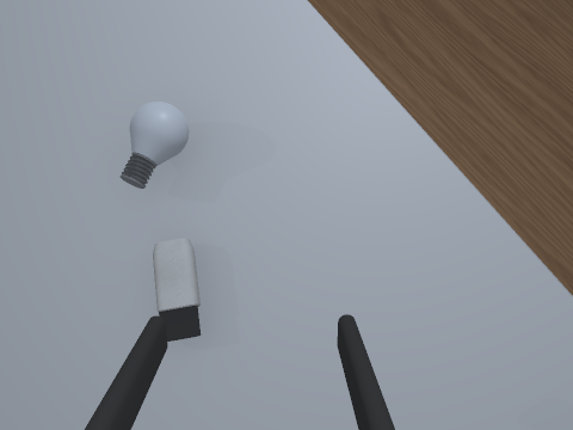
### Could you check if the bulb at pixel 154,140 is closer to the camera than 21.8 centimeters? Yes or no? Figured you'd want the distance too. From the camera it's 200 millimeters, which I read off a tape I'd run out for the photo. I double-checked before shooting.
Yes.

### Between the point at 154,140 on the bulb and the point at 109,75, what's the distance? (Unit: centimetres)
7.6

